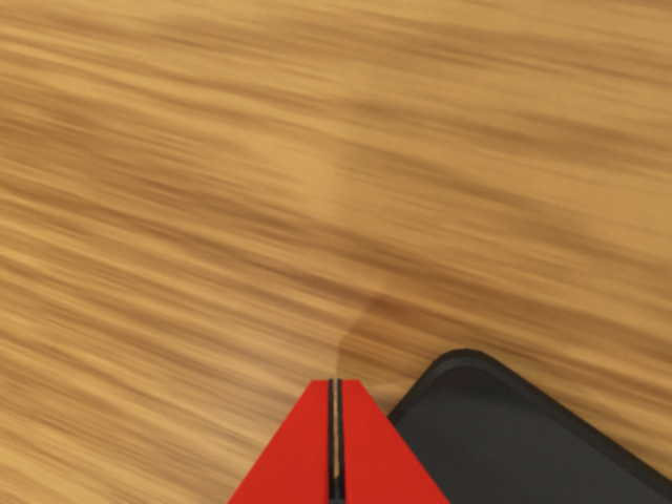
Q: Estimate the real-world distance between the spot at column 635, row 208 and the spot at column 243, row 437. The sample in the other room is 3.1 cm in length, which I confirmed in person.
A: 12.4 cm
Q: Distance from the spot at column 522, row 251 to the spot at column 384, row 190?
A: 3.6 cm
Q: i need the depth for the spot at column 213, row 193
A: 12.2 cm
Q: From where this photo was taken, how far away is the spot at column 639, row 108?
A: 9.2 cm
